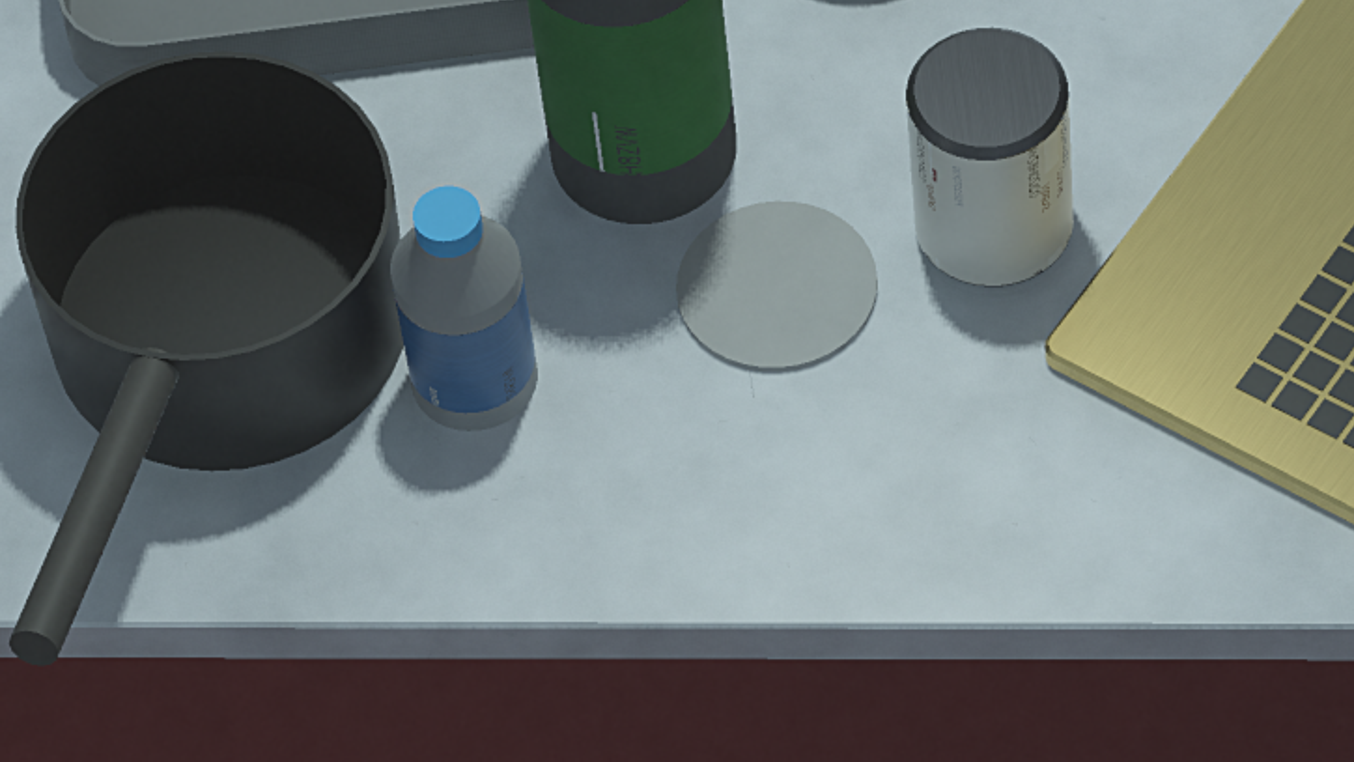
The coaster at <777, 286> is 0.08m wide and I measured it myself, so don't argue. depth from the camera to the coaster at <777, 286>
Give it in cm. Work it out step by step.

Actual span = 8.0 cm (your figure)
Edges: (677, 286), (876, 286)
Span in pixels = 876 − 677 = 199 px
Focal length ≈ 6550 px
Distance = focal length × actual span / span in pixels = 6550 × 8.0 / 199 = 263.3 cm
